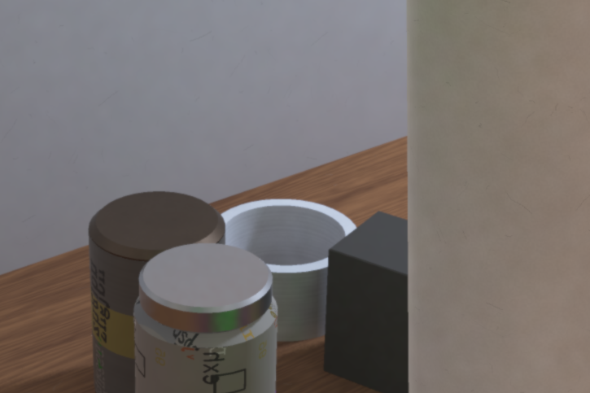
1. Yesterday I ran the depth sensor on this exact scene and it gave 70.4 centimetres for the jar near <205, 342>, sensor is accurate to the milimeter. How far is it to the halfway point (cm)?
35.2 centimetres
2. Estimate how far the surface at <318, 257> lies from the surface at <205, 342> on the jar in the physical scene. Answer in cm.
24.3 centimetres
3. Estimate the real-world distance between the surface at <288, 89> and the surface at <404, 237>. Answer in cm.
22.5 centimetres
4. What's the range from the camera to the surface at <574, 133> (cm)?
45.4 centimetres
